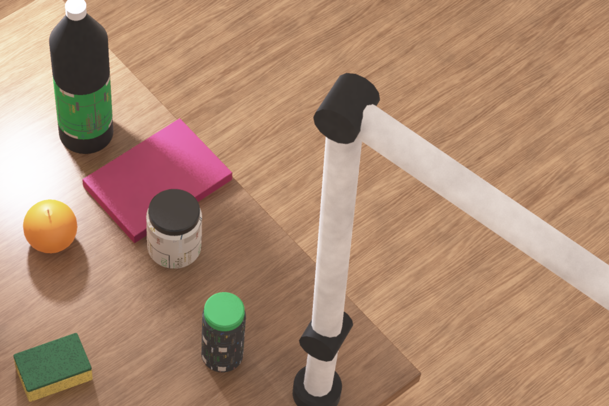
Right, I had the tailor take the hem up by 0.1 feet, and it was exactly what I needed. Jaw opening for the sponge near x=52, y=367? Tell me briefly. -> 0.3 feet, roughly.
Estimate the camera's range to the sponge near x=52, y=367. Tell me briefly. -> Estimated at 7.6 feet.
